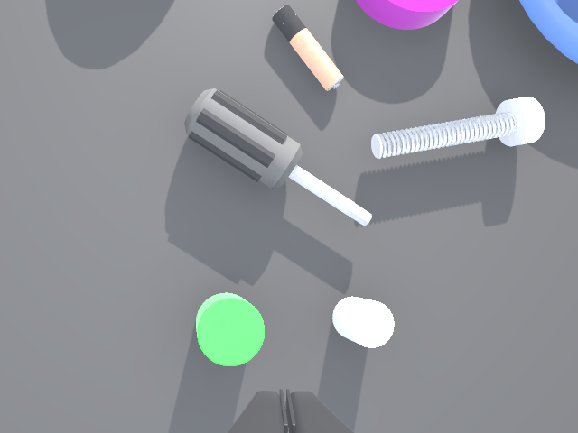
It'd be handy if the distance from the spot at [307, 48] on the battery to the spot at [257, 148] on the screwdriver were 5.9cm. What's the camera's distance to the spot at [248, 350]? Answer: ~20.5cm
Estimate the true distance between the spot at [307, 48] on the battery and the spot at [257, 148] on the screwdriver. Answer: ~6.1cm
